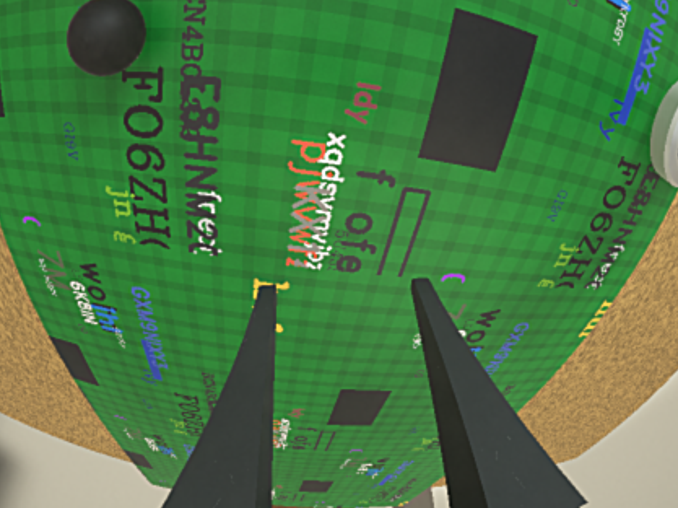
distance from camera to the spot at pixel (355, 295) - 27.6 cm
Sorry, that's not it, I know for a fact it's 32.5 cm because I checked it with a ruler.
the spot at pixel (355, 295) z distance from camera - 32.5 cm
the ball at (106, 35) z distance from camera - 14 cm
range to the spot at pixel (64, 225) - 26.7 cm
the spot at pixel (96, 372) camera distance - 41.5 cm
